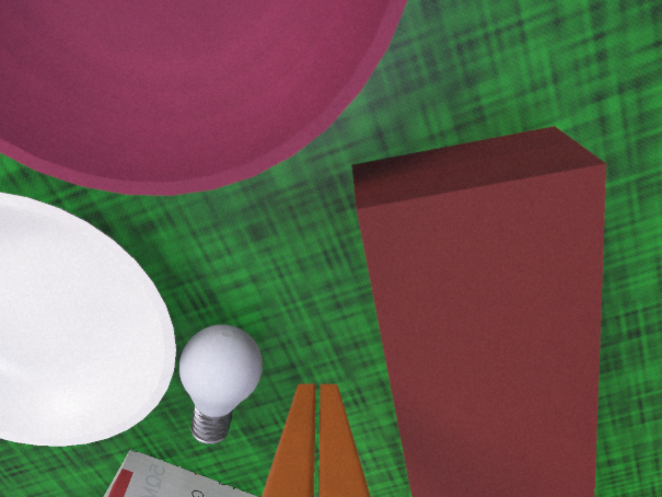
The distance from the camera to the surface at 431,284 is 0.127 m.
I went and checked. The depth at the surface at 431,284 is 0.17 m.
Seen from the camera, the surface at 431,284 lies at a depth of 0.17 m.
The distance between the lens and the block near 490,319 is 0.176 m.
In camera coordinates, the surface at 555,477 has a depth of 0.209 m.
